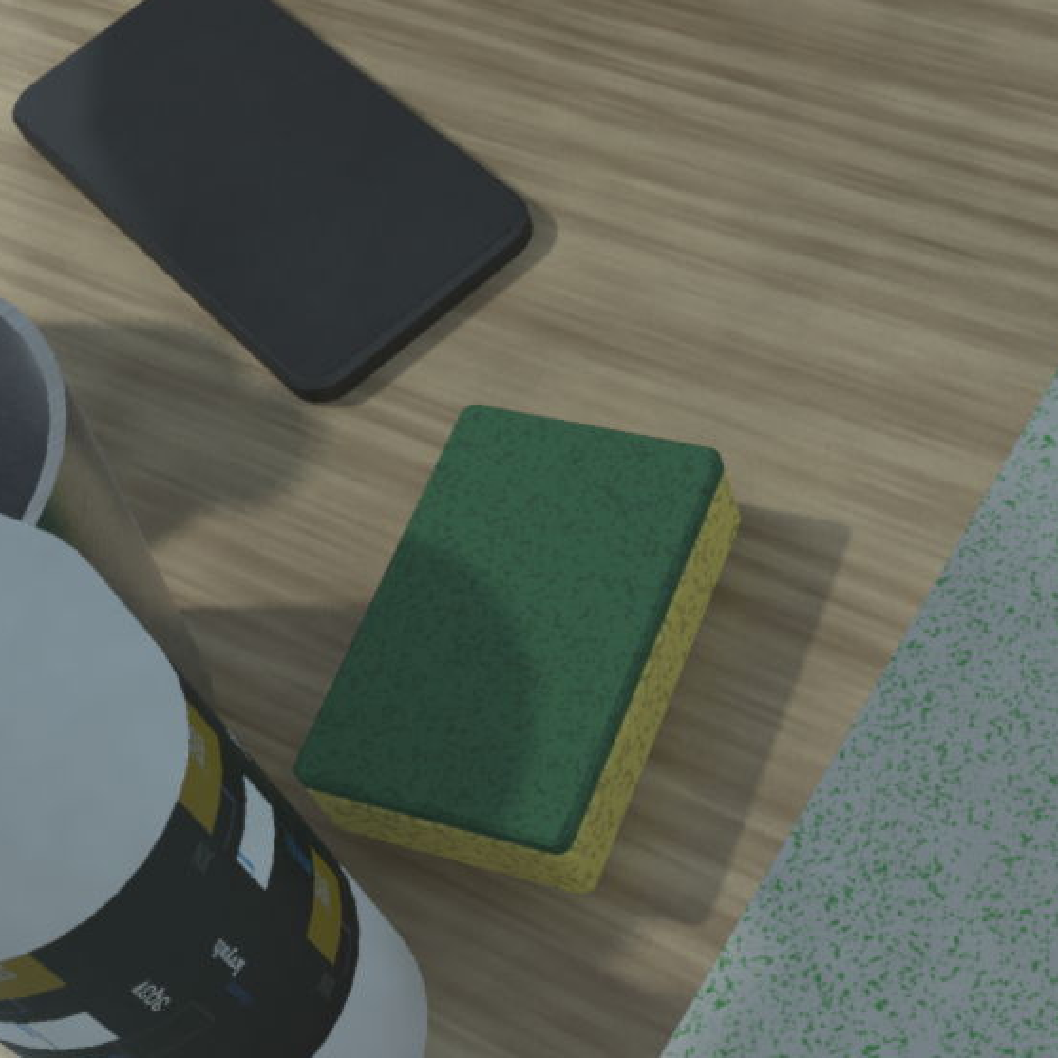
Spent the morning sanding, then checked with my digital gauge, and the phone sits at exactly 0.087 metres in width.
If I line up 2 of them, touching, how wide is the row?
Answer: 0.174 metres.
